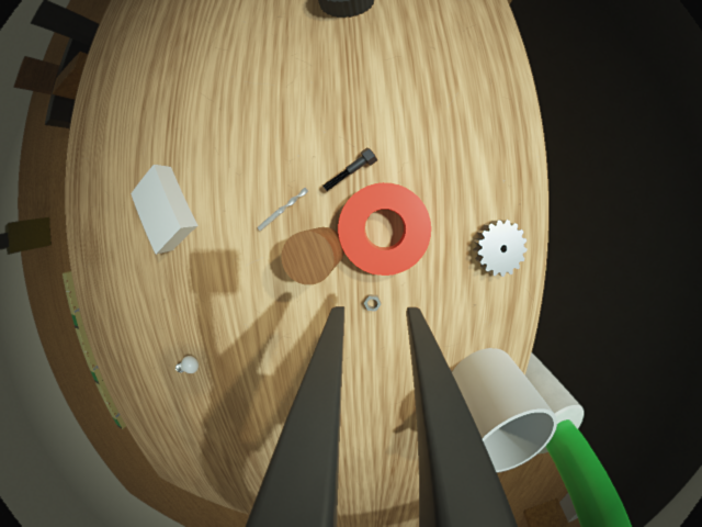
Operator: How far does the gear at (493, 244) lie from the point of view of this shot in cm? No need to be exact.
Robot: around 19 centimetres
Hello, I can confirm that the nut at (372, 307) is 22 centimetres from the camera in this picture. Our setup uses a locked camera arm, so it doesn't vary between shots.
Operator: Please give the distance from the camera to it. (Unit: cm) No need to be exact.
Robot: 22 centimetres
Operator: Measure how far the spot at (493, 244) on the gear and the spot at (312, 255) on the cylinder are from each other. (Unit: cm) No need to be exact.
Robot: around 14 centimetres
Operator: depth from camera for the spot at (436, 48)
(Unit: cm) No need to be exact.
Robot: around 17 centimetres
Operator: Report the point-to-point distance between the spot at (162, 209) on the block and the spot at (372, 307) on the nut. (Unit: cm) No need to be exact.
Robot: around 22 centimetres
